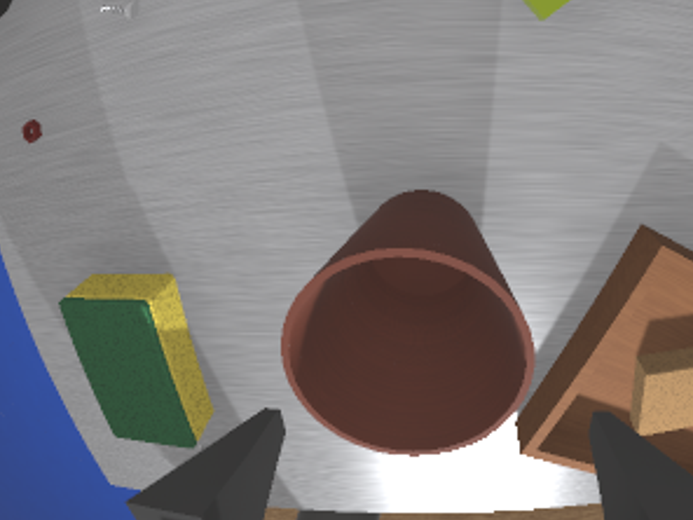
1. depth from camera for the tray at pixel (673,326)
Roughly 10 inches.
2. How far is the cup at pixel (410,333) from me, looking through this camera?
Roughly 9.8 inches.
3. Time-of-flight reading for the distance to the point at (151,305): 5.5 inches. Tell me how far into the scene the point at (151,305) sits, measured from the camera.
5.5 inches.
